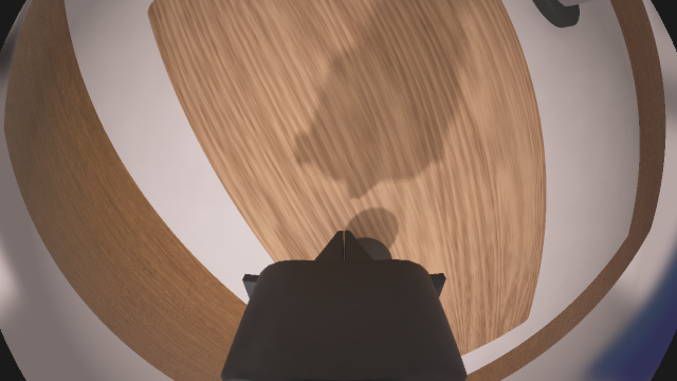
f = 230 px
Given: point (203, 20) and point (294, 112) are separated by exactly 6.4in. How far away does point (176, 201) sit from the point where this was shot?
10in
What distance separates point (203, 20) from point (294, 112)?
6.4in
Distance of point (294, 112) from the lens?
8.6in
